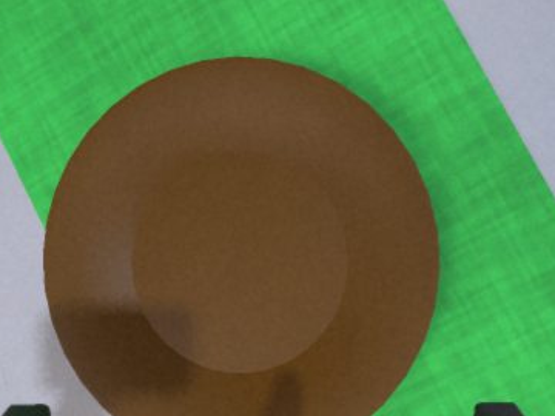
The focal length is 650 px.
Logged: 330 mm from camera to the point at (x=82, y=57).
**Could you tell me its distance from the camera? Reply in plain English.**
The camera is separated from the point at (x=82, y=57) by 330 mm.

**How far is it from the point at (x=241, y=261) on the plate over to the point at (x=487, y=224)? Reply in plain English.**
The segment joining the point at (x=241, y=261) on the plate and the point at (x=487, y=224) has a length of 112 mm.

